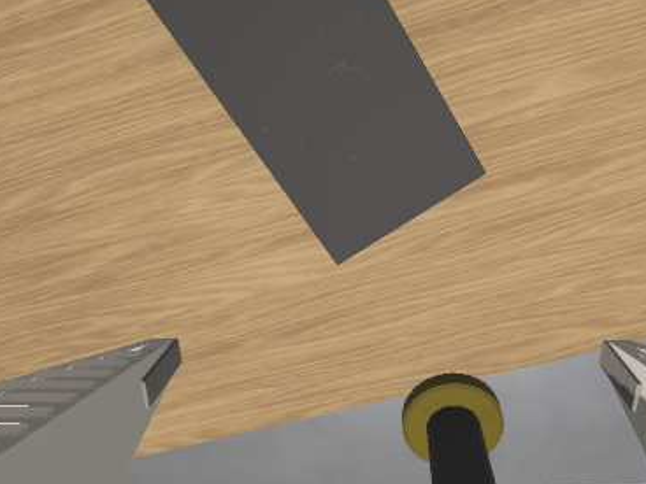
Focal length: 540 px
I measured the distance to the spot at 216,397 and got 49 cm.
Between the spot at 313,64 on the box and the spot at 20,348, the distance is 35.7 cm.
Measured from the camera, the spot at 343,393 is 47.4 cm away.
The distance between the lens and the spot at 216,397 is 49 cm.
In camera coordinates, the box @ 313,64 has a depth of 36.3 cm.
